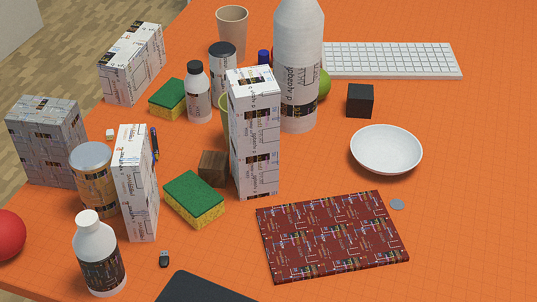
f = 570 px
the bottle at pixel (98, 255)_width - 5.6 centimetres.
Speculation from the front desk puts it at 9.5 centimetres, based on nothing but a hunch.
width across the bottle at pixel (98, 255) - 5.6 centimetres.
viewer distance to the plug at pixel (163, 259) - 88.4 centimetres.
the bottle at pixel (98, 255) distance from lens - 78 centimetres.
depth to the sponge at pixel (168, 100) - 113 centimetres.
